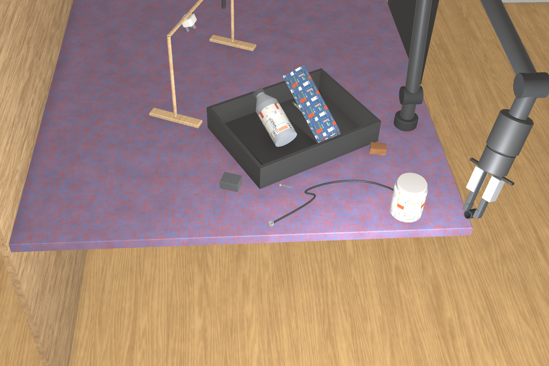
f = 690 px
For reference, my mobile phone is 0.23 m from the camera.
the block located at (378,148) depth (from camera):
1.96 m
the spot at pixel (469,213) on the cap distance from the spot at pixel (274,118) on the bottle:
0.6 m
